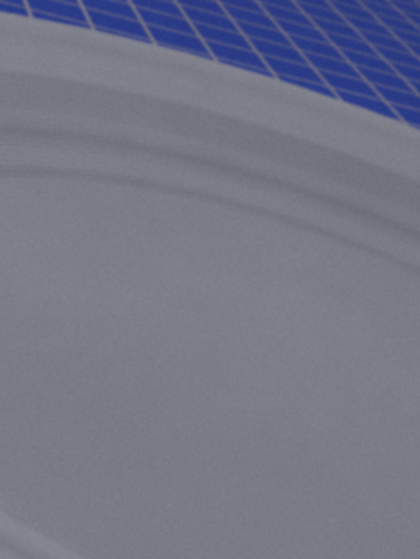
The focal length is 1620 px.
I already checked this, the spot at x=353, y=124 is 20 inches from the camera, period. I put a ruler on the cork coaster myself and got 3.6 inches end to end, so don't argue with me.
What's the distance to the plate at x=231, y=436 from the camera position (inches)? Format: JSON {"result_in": 12.8}
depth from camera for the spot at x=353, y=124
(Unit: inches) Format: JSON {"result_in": 20}
